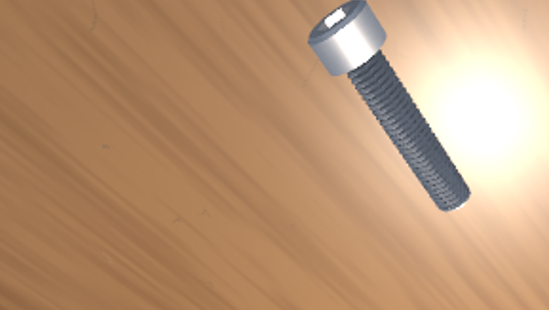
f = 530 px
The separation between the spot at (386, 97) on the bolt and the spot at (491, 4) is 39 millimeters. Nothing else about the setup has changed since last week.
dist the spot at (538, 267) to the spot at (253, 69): 125 millimeters
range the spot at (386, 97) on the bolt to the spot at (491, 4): 39 millimeters
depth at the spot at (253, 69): 154 millimeters
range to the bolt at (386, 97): 142 millimeters
